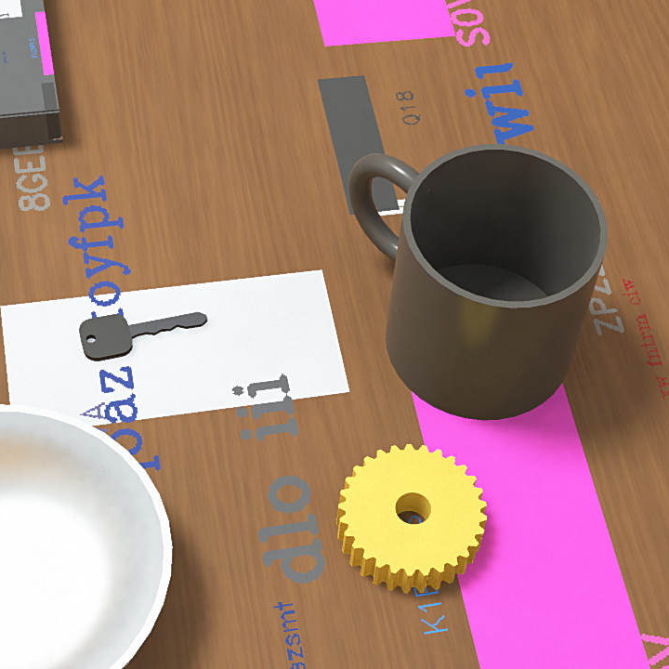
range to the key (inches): 27.9
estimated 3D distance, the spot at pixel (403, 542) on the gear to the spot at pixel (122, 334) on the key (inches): 6.1
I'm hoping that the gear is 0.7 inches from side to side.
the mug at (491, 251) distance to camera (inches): 29.3
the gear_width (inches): 2.3
